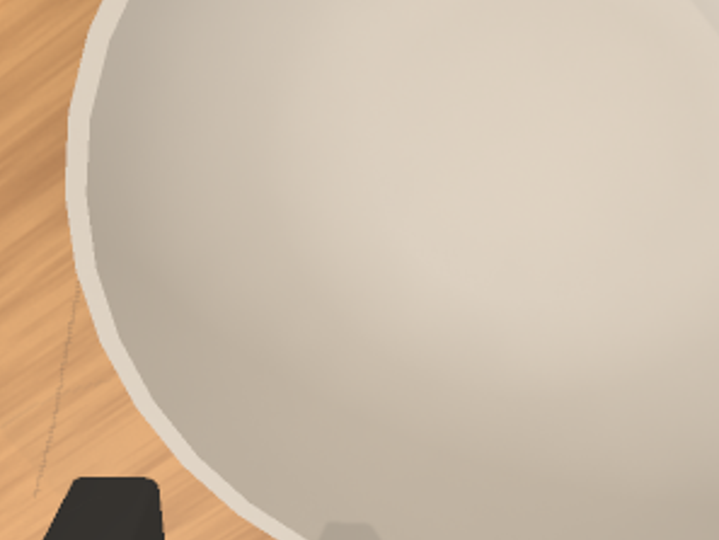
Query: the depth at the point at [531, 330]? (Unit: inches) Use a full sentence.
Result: The point at [531, 330] has a depth from the camera of 8.2 in.
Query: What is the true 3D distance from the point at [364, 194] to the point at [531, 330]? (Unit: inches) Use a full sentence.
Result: The direct distance between the point at [364, 194] and the point at [531, 330] works out to 1.6 in.
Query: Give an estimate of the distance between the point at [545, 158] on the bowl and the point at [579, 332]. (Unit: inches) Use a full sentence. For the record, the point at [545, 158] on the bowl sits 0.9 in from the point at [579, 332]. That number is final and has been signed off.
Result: Measured point to point, the point at [545, 158] on the bowl and the point at [579, 332] are 0.9 in apart.
